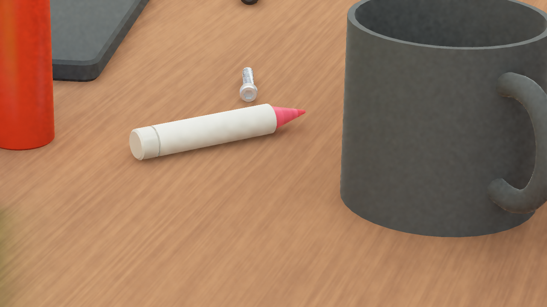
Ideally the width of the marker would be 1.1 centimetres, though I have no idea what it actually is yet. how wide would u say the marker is about 1.5 centimetres
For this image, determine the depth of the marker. about 70.2 centimetres
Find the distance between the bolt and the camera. about 76.6 centimetres
